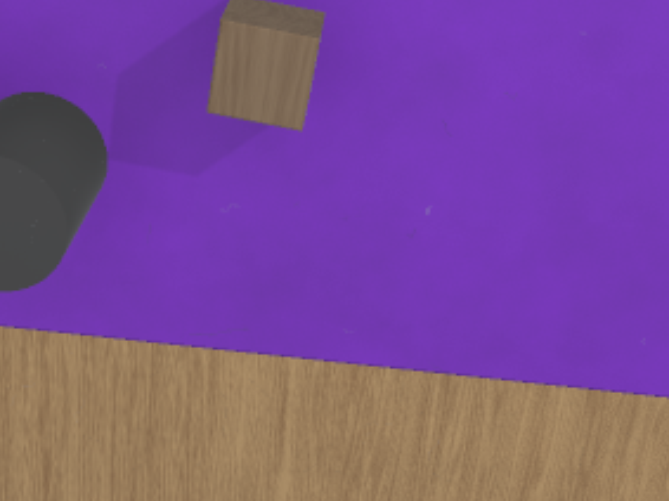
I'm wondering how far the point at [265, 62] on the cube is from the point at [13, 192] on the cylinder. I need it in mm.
approx 89 mm

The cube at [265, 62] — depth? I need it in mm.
About 384 mm.

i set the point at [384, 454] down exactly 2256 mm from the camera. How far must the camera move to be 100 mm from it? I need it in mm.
That comes to 2156 mm.

